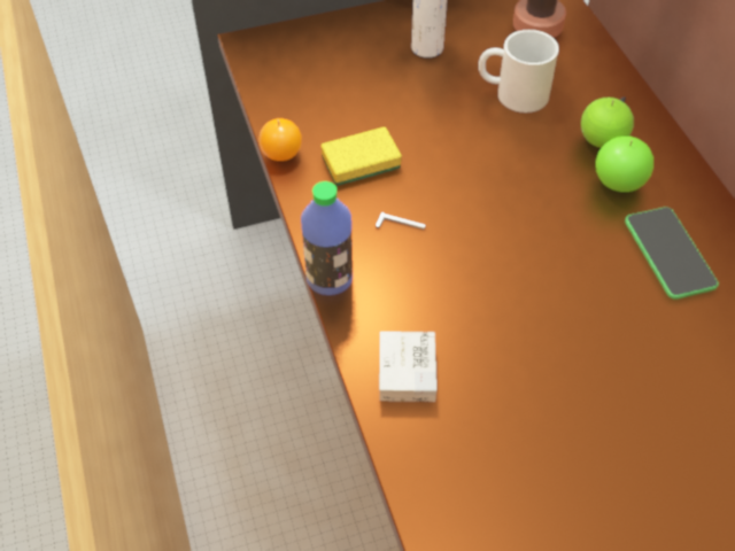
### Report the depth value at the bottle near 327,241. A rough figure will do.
Relative to the camera, the bottle near 327,241 sits at a depth of 47 in.

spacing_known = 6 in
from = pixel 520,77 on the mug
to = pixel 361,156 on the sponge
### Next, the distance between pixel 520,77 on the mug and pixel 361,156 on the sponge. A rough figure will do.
From pixel 520,77 on the mug to pixel 361,156 on the sponge it is 6 in.

